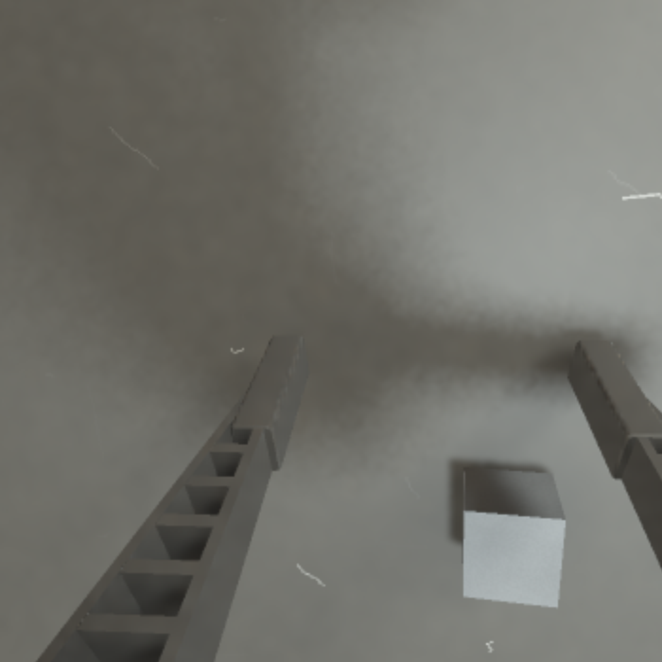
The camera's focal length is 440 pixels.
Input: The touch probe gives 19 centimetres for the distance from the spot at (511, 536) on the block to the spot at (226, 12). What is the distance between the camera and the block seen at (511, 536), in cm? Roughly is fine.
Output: 15 centimetres
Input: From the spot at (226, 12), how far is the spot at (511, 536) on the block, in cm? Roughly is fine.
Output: 19 centimetres
